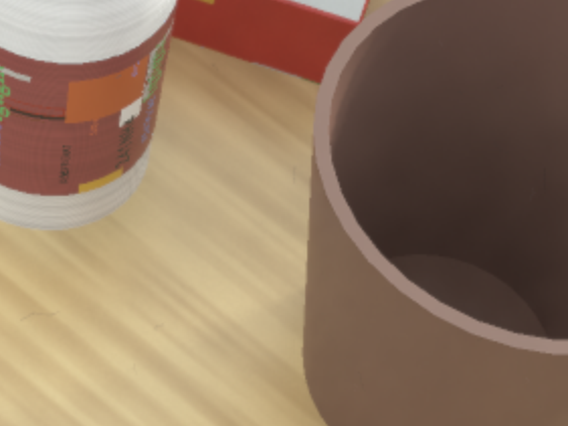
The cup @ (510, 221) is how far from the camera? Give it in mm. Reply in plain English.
The distance from the camera to the cup @ (510, 221) is 425 mm.

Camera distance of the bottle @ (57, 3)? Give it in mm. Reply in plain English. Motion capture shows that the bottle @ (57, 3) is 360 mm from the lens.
The depth of the bottle @ (57, 3) is 360 mm.

